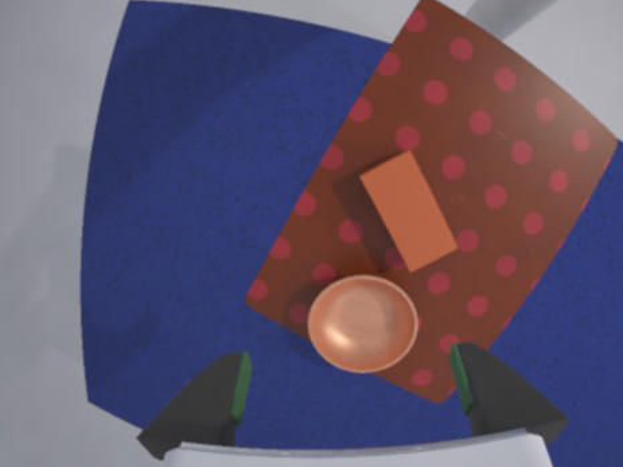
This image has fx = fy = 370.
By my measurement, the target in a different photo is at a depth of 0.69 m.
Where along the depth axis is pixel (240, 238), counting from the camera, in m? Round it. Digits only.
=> 0.39
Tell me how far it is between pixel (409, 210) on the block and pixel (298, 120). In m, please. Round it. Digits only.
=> 0.14
